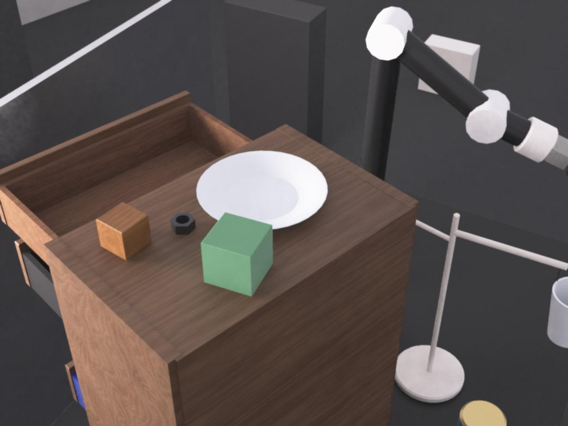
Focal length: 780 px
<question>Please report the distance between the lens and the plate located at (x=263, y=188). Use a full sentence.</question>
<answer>The plate located at (x=263, y=188) is at a depth of 101cm.</answer>
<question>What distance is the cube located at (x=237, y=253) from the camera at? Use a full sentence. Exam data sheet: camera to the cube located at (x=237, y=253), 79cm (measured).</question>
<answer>The distance between the lens and the cube located at (x=237, y=253) is 79cm.</answer>
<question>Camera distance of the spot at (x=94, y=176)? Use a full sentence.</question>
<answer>The camera is separated from the spot at (x=94, y=176) by 112cm.</answer>
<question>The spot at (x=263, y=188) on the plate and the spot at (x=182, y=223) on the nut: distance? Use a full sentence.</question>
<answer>In the real scene, the spot at (x=263, y=188) on the plate and the spot at (x=182, y=223) on the nut are separated by 11cm, point to point.</answer>
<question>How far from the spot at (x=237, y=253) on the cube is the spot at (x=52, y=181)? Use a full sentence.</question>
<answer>A string stretched from the spot at (x=237, y=253) on the cube to the spot at (x=52, y=181) would measure 40cm.</answer>
